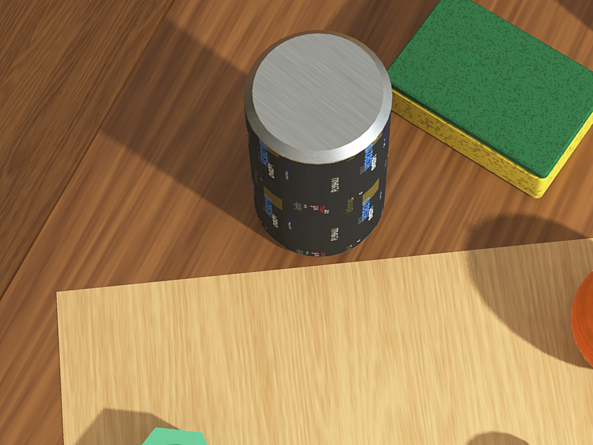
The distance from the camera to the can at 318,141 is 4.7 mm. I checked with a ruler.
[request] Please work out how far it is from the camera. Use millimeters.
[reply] That 4.7 mm doesn't fit this picture. I'd estimate 736 mm.
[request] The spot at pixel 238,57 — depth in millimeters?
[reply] about 889 mm
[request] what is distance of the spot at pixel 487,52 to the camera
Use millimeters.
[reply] about 852 mm
